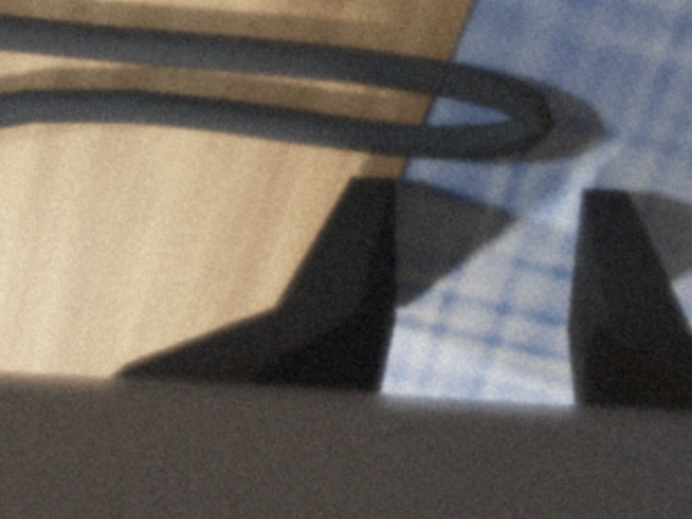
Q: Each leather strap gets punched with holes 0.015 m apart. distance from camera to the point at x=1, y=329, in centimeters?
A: I'd estimate 10.6 centimetres.
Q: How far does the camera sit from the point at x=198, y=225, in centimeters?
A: Roughly 9.3 centimetres from the viewpoint.
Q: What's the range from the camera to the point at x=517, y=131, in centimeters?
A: Approximately 7.7 centimetres.
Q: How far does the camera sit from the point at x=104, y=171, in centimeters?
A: That's 9.1 centimetres.
